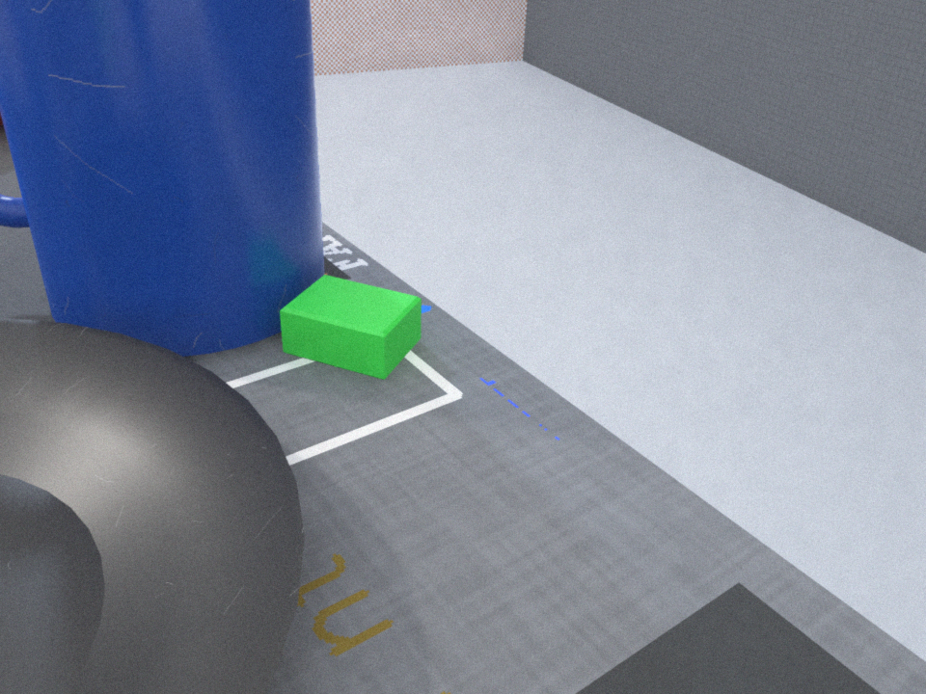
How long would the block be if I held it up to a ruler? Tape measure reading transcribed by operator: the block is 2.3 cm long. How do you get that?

Real size = 2.3 cm (your figure)
So the length is 2.3 cm.
